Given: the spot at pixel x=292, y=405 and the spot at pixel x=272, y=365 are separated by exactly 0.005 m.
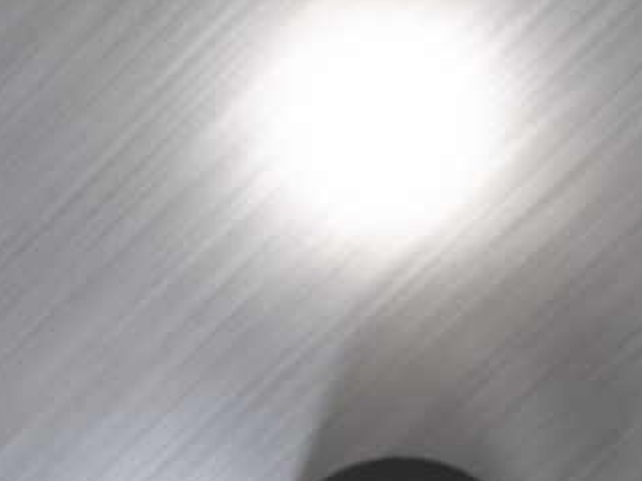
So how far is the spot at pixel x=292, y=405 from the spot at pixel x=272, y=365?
You said it's 0.005 m.
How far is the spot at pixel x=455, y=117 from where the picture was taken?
That's 0.106 m.
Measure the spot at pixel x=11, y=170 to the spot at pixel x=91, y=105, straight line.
I get 0.011 m.
